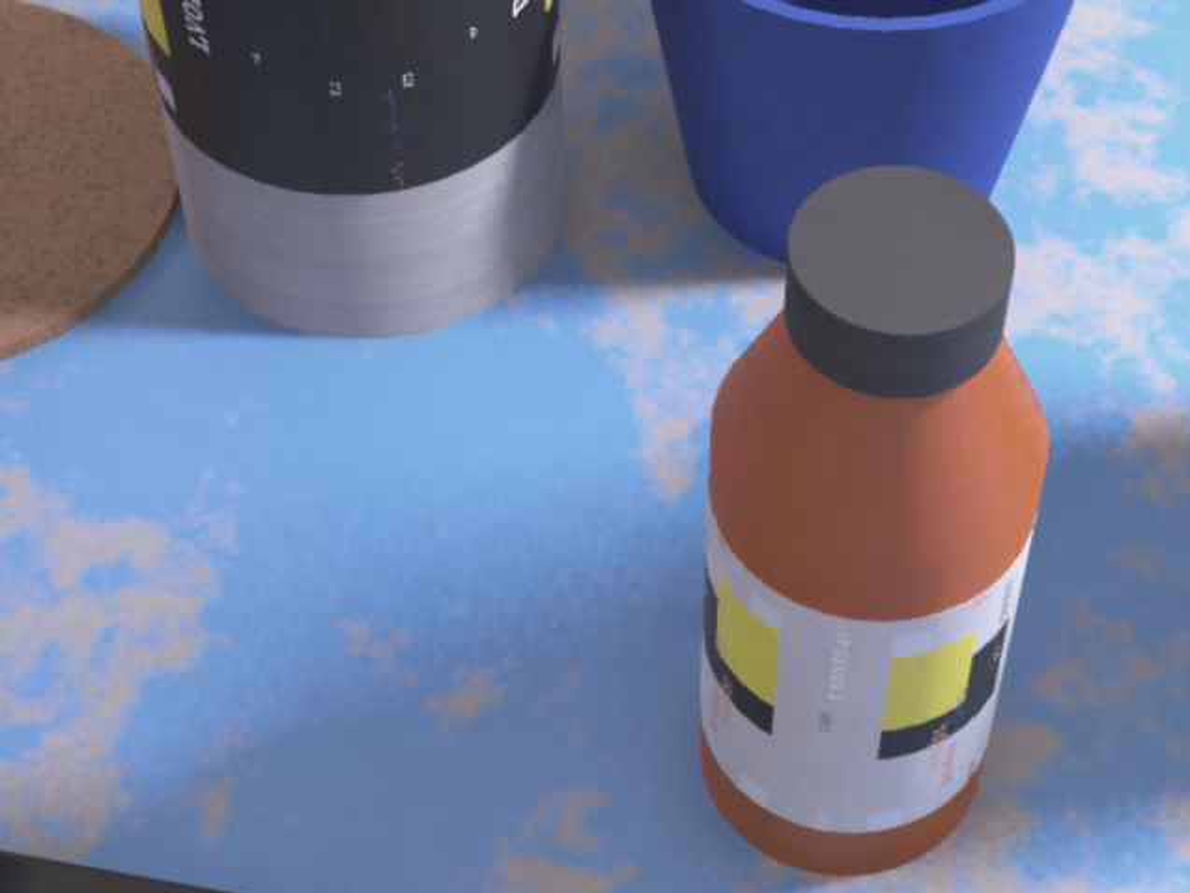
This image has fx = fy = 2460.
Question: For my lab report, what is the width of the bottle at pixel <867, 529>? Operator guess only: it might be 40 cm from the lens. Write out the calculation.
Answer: Distance from the camera: about 35.3 cm
Endpoints: (706, 512), (1032, 529)
Size in the image = sqrt((1032 - 706)^2 + (529 - 512)^2) = 326 px
Actual size = distance from the camera * size in the image / focal length = 35.3 * 326 / 2460 = 4.7 cm
